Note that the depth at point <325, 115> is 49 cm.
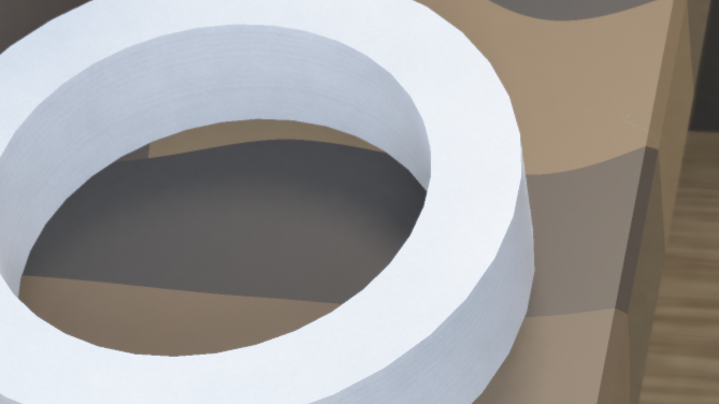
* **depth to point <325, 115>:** 49 cm
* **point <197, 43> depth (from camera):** 48.2 cm
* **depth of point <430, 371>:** 43.2 cm
